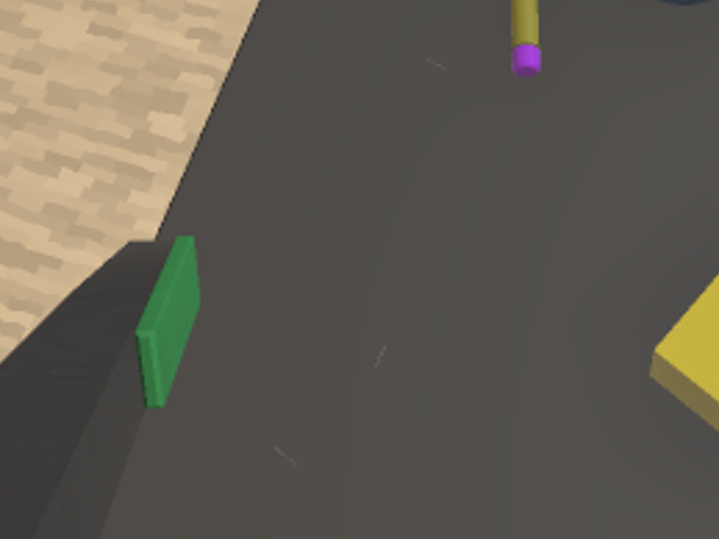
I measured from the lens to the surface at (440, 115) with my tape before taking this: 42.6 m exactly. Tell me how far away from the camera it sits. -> 42.6 m can't be right. It looks like about 42.6 centimeters.
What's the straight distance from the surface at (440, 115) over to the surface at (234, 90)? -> ~7.9 centimeters
